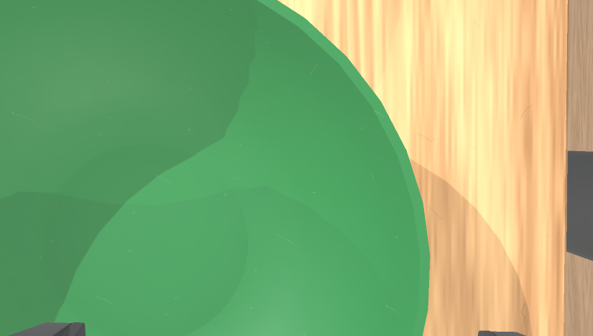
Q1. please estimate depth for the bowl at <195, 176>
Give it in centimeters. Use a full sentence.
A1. The camera sees the bowl at <195, 176> at a depth of 19.5 centimetres.

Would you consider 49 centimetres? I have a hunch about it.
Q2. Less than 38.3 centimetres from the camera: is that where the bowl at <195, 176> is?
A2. Yes.

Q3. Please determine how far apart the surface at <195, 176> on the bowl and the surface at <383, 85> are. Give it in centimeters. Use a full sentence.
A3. The direct distance between the surface at <195, 176> on the bowl and the surface at <383, 85> works out to 8 centimetres.

